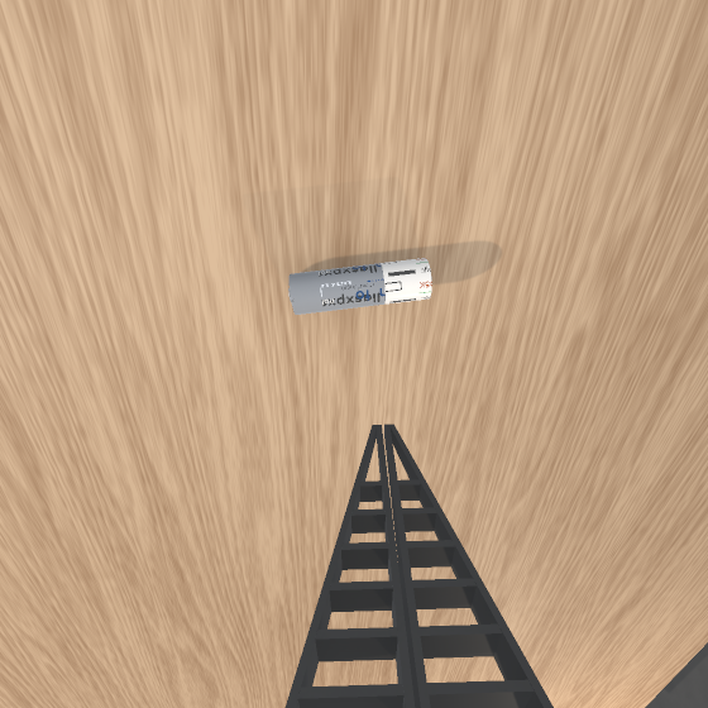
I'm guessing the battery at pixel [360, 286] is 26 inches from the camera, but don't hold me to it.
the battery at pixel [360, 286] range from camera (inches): 8
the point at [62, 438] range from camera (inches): 10
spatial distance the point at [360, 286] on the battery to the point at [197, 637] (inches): 15
